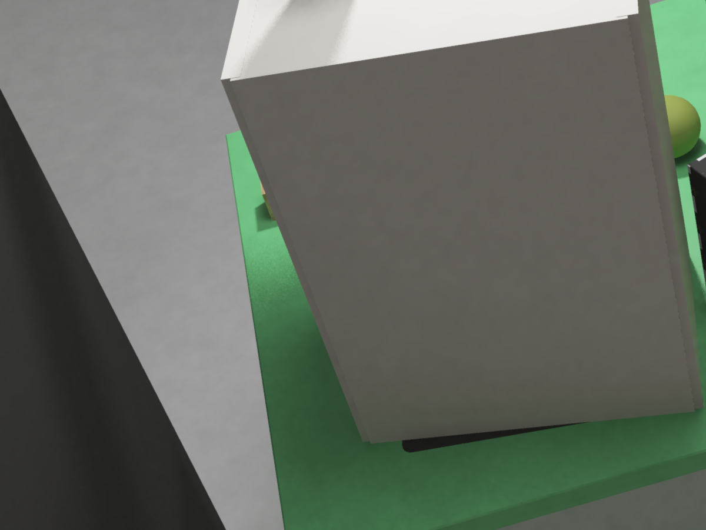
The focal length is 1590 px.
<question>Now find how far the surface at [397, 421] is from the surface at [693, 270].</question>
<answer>0.38m</answer>
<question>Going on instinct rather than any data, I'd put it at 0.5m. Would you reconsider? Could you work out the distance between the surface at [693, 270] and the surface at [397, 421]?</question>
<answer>0.38m</answer>
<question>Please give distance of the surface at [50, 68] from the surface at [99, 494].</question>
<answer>2.28m</answer>
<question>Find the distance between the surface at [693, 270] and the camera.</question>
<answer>1.76m</answer>
